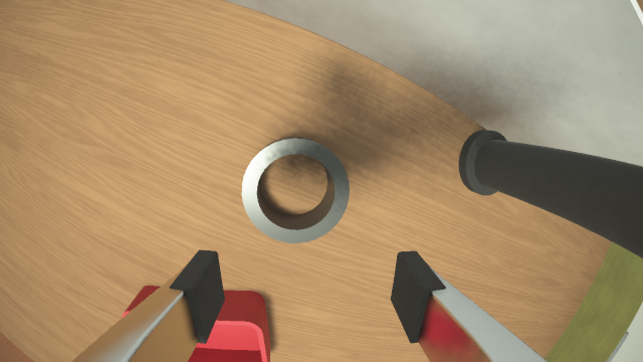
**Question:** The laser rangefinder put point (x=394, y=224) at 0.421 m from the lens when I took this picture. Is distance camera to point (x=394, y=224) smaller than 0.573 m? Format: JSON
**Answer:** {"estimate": true}

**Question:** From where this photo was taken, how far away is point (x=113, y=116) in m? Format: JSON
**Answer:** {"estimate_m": 0.327}

